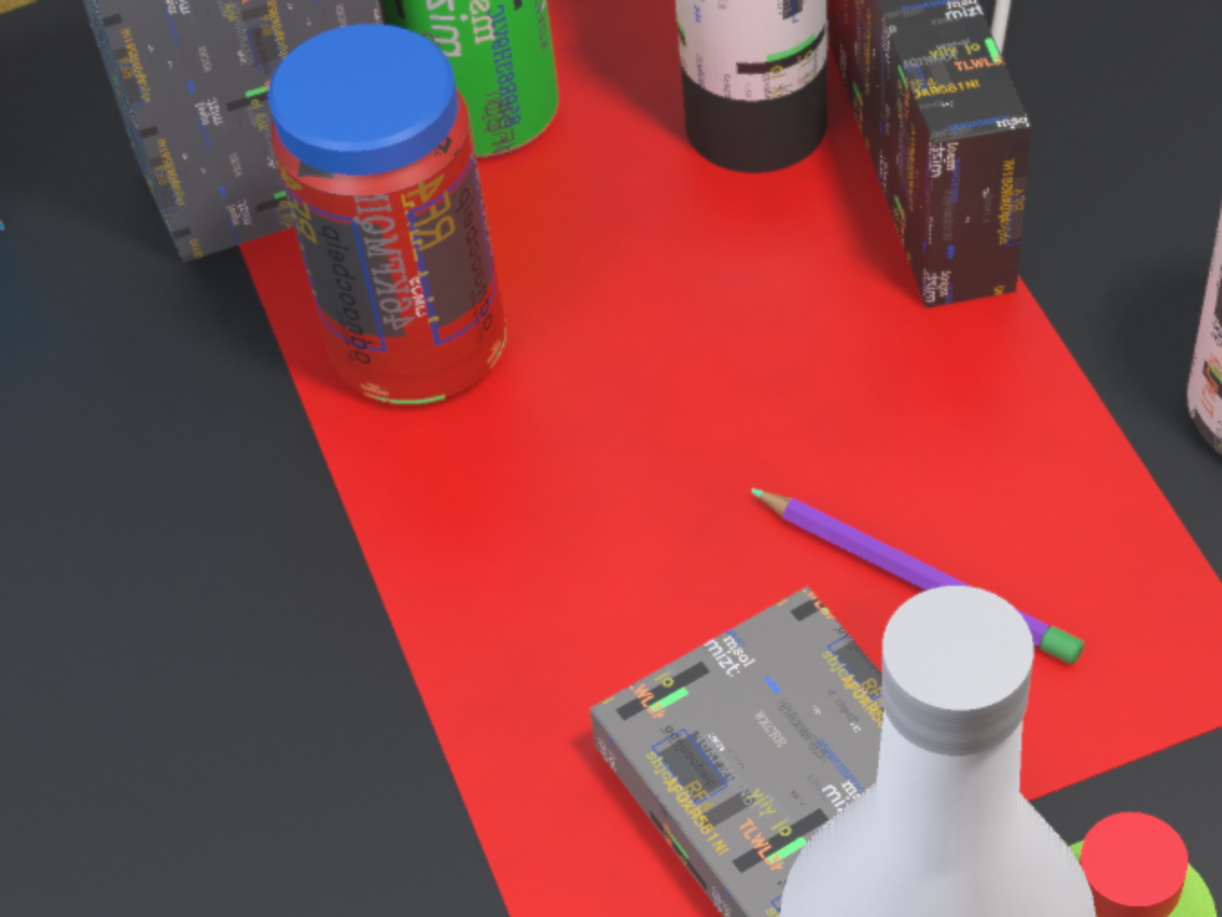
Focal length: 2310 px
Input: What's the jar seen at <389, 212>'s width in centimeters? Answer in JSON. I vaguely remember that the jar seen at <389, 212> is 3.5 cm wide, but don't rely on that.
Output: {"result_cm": 6.7}
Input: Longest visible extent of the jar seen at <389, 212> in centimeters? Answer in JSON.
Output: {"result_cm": 14.1}
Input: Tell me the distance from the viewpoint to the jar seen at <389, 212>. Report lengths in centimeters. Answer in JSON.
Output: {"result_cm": 79.6}
